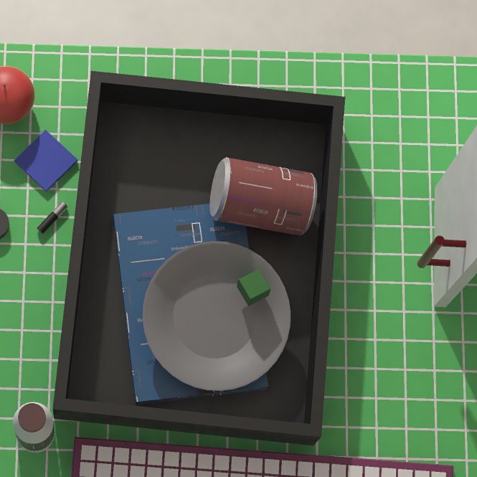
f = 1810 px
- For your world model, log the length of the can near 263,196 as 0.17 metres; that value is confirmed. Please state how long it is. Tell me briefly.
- It's 0.17 metres long.
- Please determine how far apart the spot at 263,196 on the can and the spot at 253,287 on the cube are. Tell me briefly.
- I get 0.14 metres.
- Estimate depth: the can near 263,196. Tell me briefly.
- The depth is 2.88 metres.
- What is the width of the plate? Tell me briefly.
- 0.24 metres wide.
